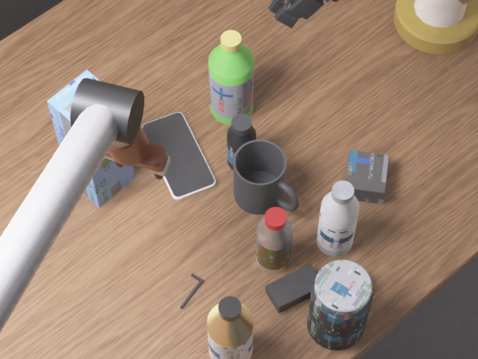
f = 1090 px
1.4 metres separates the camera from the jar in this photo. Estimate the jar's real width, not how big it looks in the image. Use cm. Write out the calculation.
Distance from the camera ≈ 140.0 cm (your figure)
Opposite edges: (310, 297), (368, 312)
Span in the image = √((368 − 310)² + (312 − 297)²) = 60 px
True span = distance from the camera × span in the image / focal length = 140.0 × 60 / 1090 = 7.7 cm
